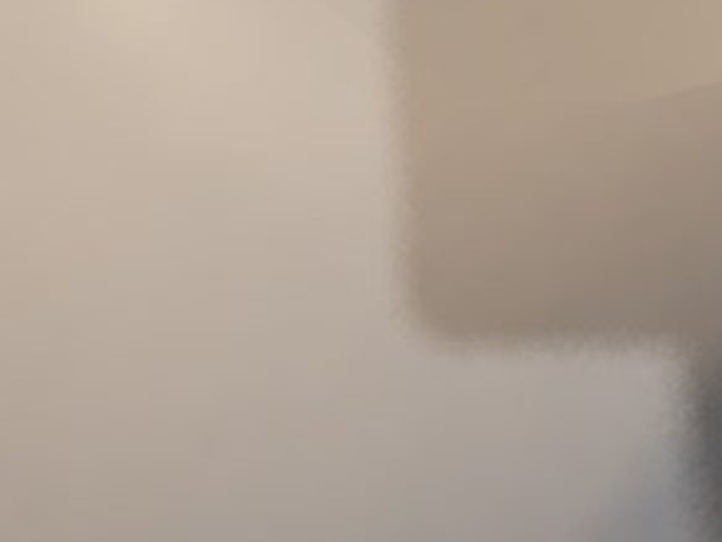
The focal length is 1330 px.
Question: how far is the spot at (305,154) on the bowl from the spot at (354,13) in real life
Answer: 18 millimetres

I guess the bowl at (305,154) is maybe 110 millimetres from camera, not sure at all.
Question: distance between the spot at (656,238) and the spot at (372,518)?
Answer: 48 millimetres

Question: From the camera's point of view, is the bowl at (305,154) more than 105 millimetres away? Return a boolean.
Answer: true

